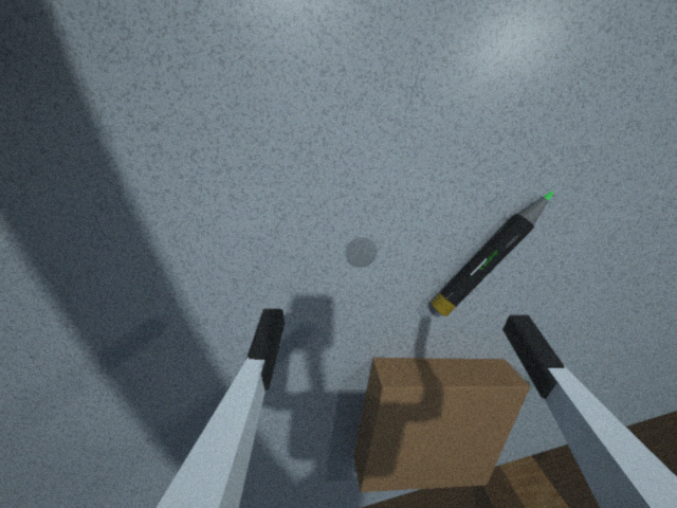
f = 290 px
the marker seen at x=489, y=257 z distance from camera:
240 millimetres
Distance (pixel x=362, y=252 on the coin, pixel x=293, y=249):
56 millimetres
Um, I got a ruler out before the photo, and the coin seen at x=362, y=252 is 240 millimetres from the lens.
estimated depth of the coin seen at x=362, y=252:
240 millimetres
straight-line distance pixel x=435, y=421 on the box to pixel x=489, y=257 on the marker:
158 millimetres
